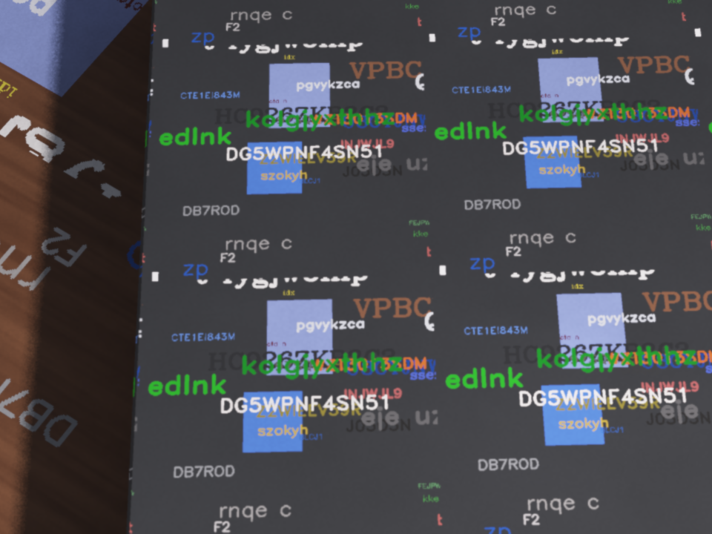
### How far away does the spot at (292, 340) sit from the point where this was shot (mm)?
Looks like 410 mm.

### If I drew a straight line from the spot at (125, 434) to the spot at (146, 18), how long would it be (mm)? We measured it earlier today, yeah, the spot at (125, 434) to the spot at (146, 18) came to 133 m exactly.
I think there's been a mix-up: it looks like 133 mm, not 133 m.

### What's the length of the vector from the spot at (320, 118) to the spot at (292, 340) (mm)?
roughly 60 mm

